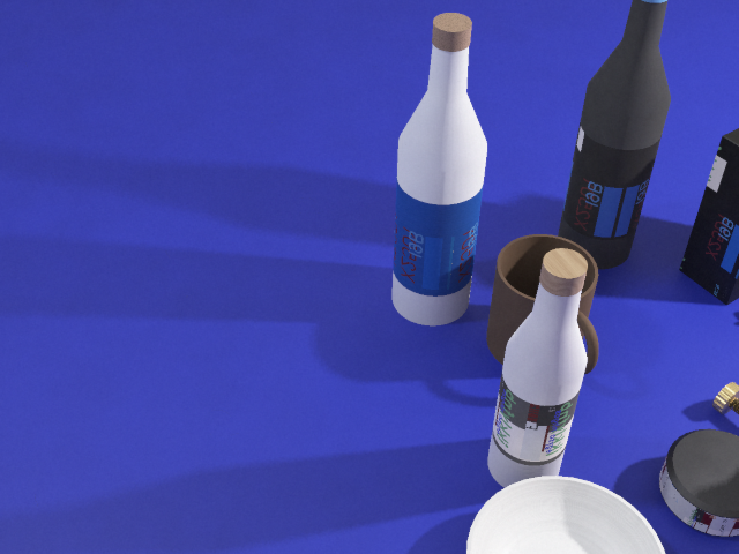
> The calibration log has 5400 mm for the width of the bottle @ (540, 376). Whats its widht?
About 57 mm, going by the photo. Is 5400 mm a typo?
